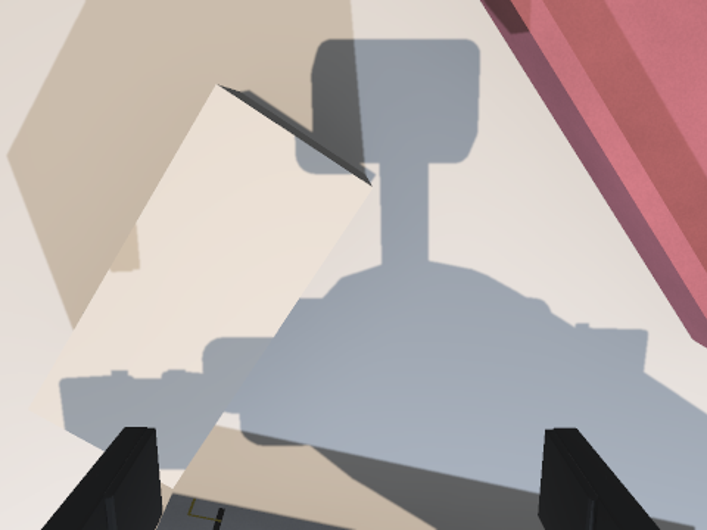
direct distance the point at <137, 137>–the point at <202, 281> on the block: 2.3 in
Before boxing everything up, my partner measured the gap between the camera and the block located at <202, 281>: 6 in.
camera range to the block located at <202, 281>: 6 in
